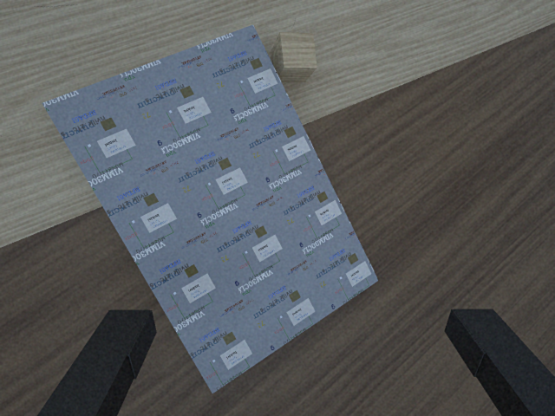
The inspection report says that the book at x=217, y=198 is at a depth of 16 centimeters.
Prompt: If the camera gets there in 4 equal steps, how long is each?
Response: Going by the figure you gave, it's 4 centimeters.

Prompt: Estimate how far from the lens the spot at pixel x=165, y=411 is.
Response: The spot at pixel x=165, y=411 has a depth from the camera of 16 centimeters.

